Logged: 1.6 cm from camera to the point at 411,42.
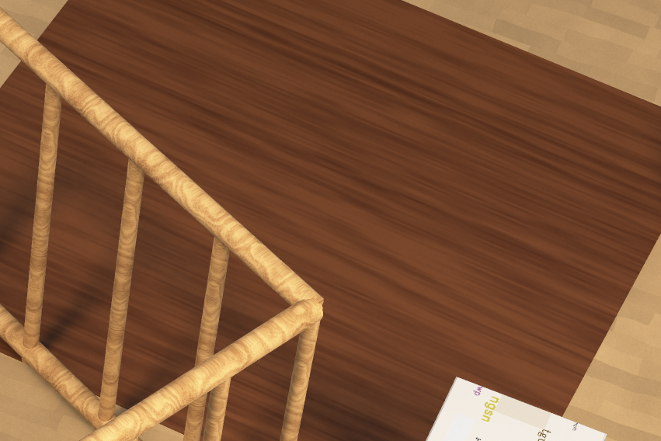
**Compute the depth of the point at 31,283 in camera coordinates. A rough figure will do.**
1.4 metres.

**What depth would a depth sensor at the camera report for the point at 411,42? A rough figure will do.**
I think there's been a mix-up: it looks like 1.6 metres, not 1.6 cm.

